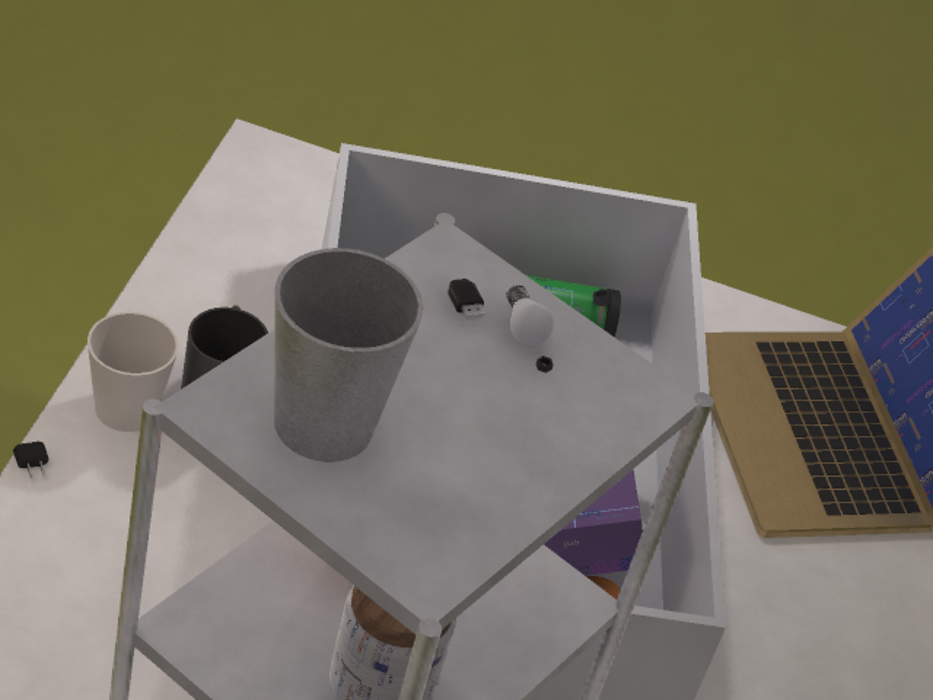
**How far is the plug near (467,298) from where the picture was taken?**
1.36 m

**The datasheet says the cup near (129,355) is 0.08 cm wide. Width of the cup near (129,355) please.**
0.08 cm can't be right. It looks like about 0.08 m.

